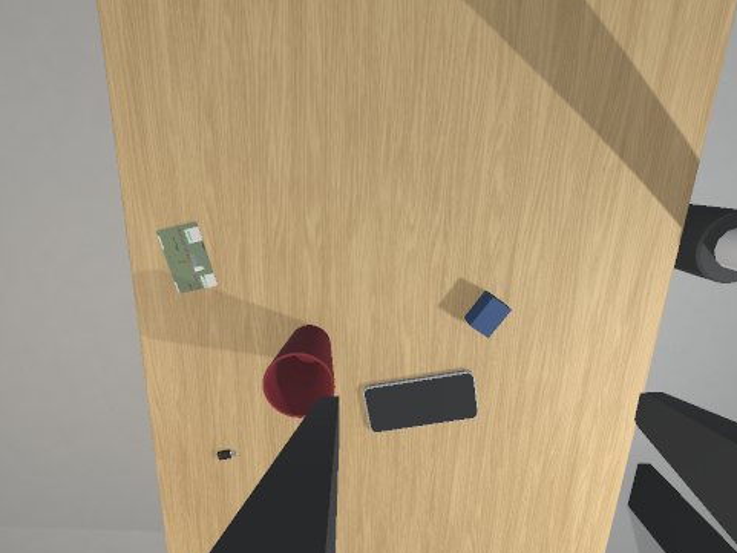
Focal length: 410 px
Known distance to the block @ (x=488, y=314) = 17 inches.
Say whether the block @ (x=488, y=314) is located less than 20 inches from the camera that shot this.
Yes.

